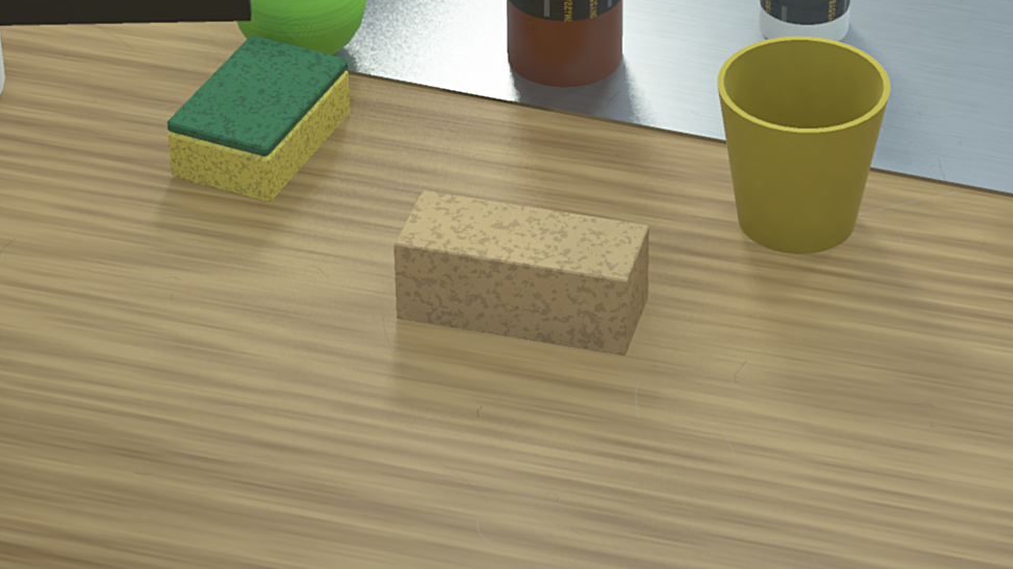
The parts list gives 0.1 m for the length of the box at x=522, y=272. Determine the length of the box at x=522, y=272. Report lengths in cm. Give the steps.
True size ≈ 10.0 cm (your figure)
So the length is 10.0 cm.
